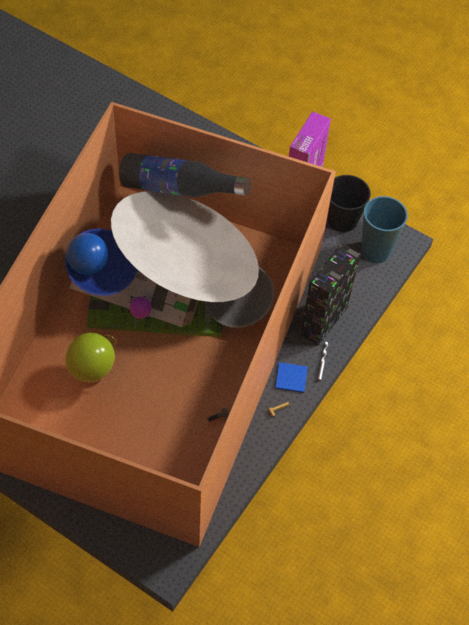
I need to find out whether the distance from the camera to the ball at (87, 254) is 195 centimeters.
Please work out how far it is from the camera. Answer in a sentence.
Relative to the camera, the ball at (87, 254) sits at a depth of 161 centimeters.
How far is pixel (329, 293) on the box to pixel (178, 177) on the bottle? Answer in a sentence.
A string stretched from pixel (329, 293) on the box to pixel (178, 177) on the bottle would measure 32 centimeters.
